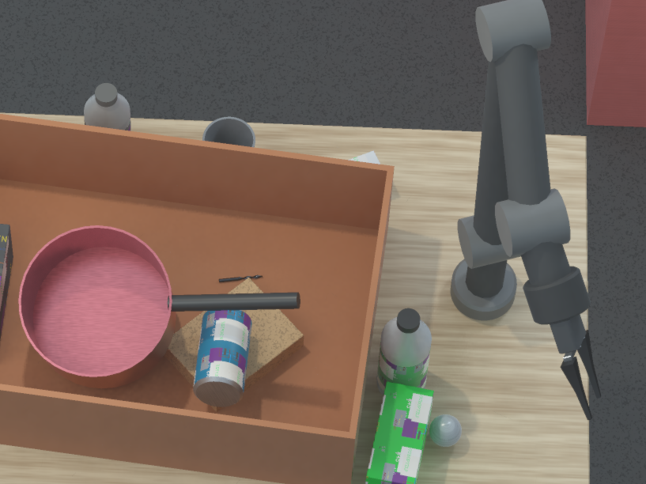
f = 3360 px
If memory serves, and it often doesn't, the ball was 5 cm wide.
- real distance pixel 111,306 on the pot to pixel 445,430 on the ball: 47 cm
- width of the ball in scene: 4 cm
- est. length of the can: 13 cm
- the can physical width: 6 cm
